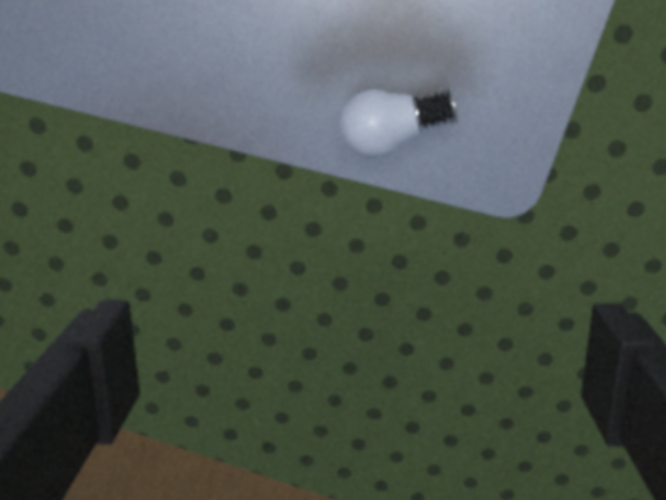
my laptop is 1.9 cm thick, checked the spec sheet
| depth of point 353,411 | 35.2 cm |
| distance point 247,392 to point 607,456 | 20.7 cm |
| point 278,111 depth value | 27.6 cm |
